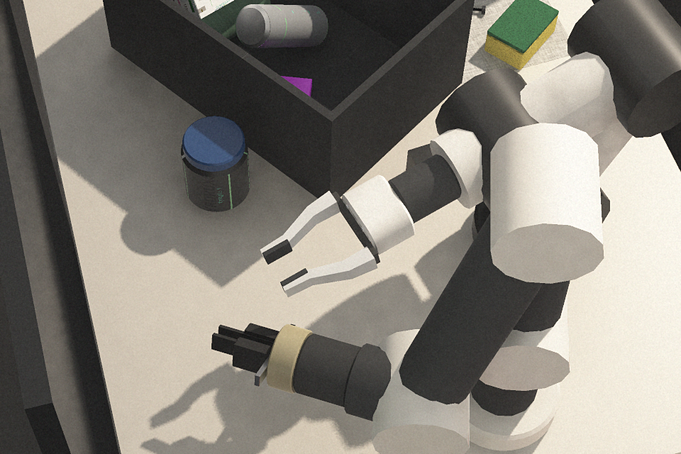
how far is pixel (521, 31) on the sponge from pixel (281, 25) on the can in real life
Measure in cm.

32 cm

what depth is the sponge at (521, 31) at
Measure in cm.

175 cm

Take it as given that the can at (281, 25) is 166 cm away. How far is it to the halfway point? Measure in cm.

83 cm

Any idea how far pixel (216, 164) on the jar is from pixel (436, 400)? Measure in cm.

41 cm

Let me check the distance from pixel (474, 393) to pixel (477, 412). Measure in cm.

2 cm

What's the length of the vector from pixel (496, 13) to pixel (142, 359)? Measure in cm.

68 cm

